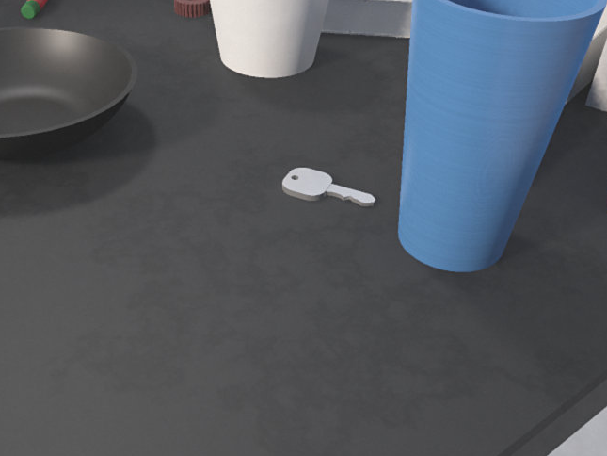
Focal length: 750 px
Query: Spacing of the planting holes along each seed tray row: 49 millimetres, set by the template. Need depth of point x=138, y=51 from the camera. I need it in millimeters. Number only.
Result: 479
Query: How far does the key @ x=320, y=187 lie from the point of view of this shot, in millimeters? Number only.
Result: 360
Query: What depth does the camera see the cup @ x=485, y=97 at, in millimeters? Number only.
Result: 264
